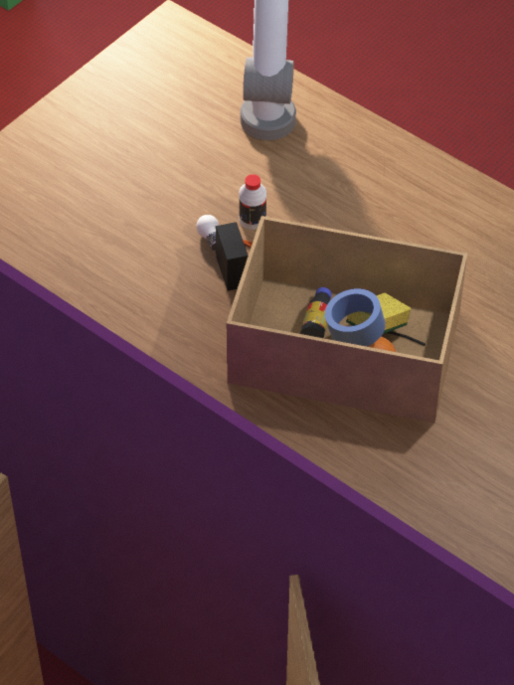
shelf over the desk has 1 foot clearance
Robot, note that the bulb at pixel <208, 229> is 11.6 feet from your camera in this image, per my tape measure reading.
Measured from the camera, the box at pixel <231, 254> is 11.2 feet away.
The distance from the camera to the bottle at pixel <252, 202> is 11.6 feet.
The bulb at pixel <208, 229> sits 11.6 feet from the camera.
